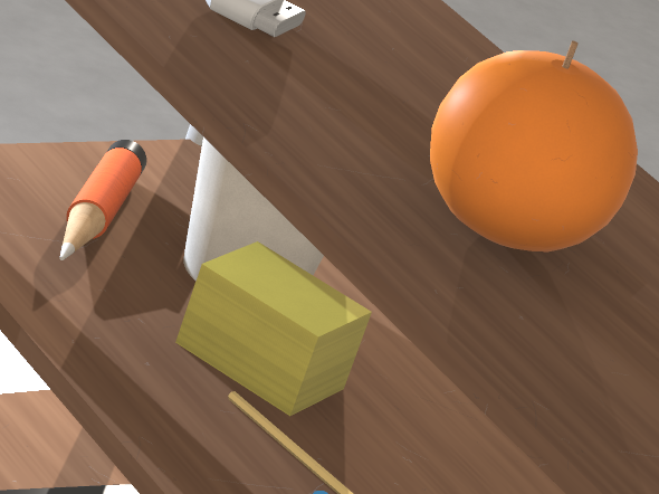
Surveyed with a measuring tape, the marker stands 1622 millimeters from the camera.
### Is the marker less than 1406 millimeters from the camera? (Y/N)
N.

